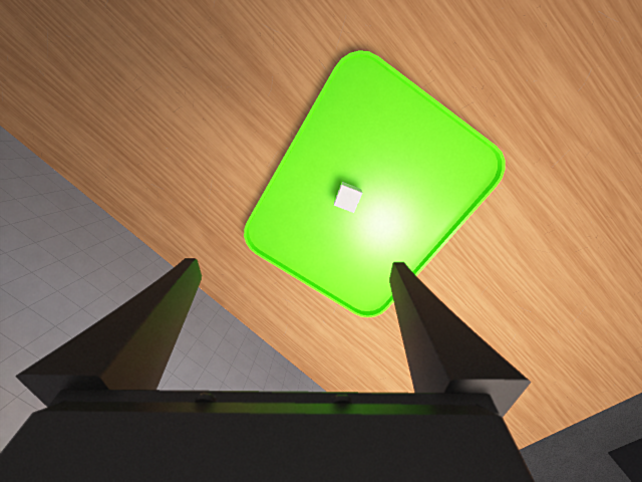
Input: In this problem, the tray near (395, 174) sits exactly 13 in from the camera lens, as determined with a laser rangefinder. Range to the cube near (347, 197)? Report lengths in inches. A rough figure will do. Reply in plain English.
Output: The camera is 13 in from the cube near (347, 197).
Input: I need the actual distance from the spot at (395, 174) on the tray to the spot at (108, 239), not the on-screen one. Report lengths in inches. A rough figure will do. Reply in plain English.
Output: Straight line: 27 in.
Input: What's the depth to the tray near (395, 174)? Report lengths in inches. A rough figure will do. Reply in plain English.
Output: 13 in from the camera.
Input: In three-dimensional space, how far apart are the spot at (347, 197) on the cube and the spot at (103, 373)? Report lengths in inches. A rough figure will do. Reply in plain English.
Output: Straight line: 11 in.
